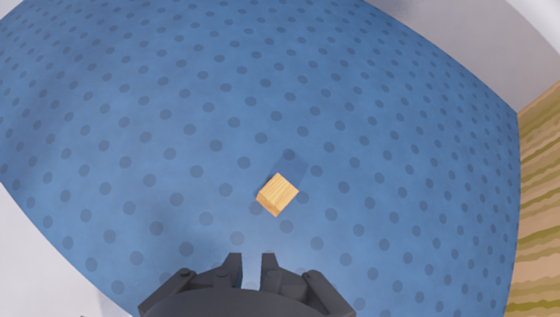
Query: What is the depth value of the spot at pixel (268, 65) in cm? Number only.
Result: 49.3
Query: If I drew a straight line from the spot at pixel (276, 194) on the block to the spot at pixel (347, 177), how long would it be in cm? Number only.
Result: 13.4
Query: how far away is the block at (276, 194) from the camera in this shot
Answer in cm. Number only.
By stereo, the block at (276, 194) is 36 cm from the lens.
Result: 36
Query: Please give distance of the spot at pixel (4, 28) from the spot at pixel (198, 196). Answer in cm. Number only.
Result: 72.9
